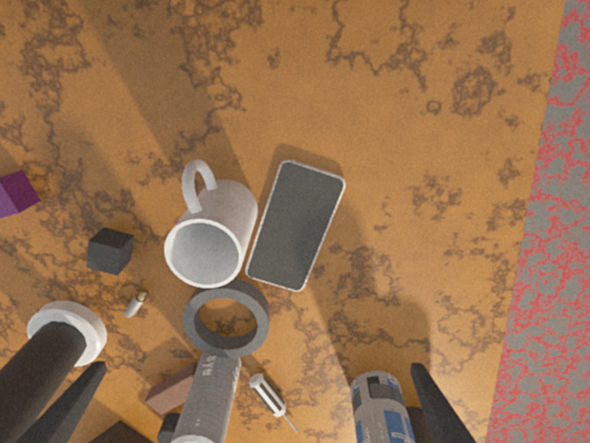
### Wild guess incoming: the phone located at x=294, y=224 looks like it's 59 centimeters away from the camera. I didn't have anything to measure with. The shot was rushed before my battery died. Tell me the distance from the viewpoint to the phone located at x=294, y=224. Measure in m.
0.419m

